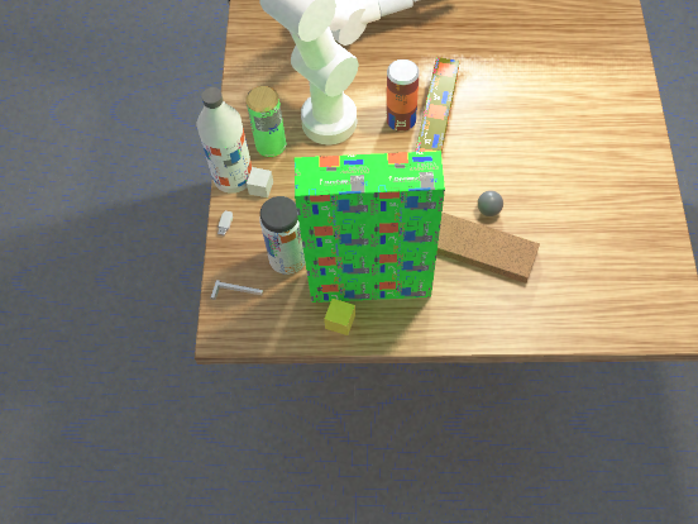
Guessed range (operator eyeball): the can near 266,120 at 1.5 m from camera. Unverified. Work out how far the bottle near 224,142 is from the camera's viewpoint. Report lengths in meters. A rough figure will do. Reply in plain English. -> Maybe 1.3 m.
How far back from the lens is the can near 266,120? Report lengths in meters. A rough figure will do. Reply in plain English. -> About 1.4 m.
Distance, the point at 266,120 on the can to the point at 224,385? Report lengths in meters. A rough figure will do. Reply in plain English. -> Estimated: 0.8 m.
